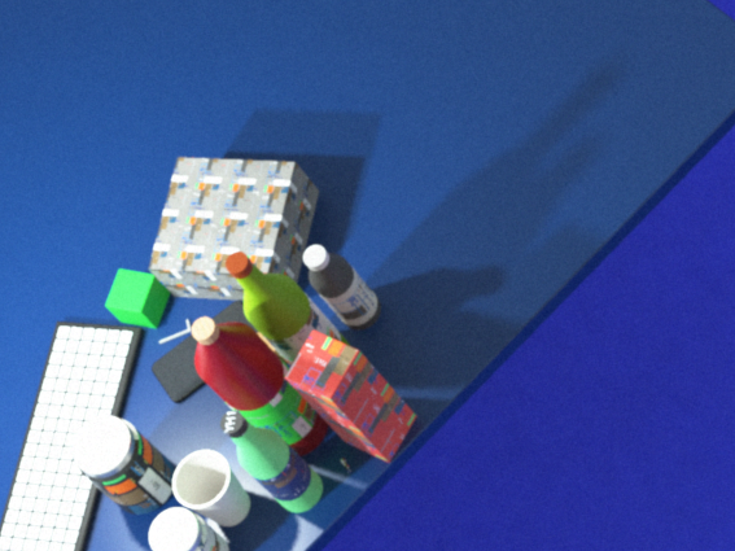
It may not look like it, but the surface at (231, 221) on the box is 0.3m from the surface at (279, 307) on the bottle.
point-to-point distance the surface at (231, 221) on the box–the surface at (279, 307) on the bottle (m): 0.3
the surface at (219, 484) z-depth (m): 4.8
